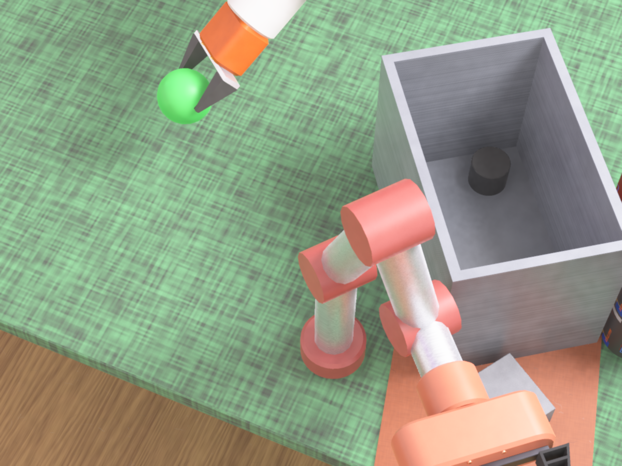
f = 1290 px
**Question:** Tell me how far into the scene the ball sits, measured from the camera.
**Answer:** Approximately 1.51m.

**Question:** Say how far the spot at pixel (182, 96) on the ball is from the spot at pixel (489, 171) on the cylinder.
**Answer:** The distance is about 0.39m.

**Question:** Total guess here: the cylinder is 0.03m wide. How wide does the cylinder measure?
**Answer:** About 0.05m.

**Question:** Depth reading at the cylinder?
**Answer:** That's 1.59m.

